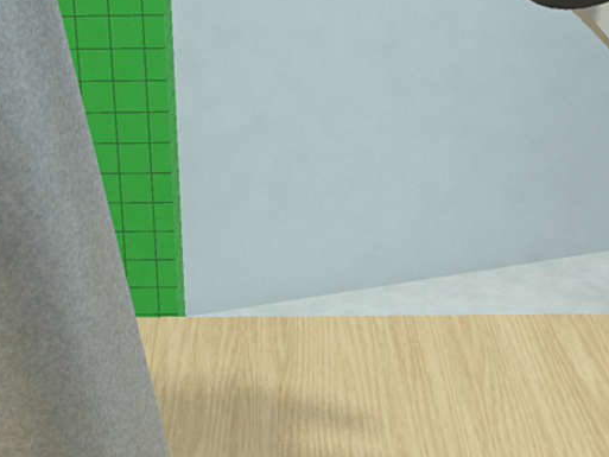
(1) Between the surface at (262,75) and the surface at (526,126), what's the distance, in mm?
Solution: 694
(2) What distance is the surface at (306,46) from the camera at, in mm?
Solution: 2762
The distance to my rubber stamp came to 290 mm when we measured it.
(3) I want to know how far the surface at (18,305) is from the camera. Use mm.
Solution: 304
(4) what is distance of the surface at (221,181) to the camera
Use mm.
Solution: 2823
